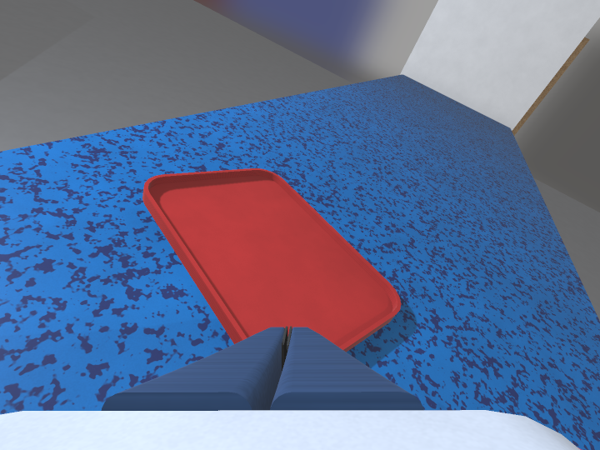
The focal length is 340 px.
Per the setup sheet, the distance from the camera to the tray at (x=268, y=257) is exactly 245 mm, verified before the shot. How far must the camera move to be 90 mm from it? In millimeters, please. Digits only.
155

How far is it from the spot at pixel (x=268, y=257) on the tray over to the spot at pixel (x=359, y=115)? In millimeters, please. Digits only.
499

